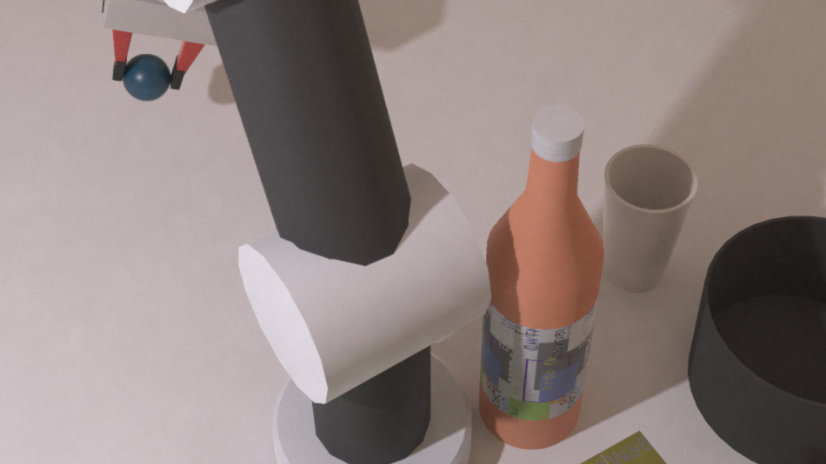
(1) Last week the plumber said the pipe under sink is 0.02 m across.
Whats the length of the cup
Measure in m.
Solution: 0.12 m
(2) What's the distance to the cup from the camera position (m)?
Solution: 0.968 m
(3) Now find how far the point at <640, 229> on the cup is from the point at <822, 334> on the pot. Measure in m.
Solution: 0.174 m
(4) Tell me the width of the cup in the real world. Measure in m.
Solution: 0.061 m
